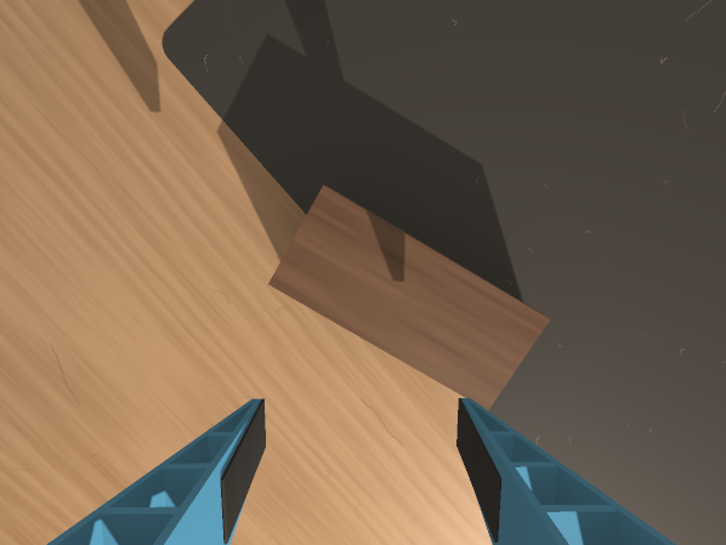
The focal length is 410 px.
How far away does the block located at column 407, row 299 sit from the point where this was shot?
About 15.2 centimeters from the camera.
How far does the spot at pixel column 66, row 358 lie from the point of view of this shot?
The camera is 19.2 centimeters from the spot at pixel column 66, row 358.
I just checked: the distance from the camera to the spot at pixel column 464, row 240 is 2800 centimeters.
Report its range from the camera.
I think there's been a mix-up: it looks like 17.6 centimeters, not 2800 centimeters.
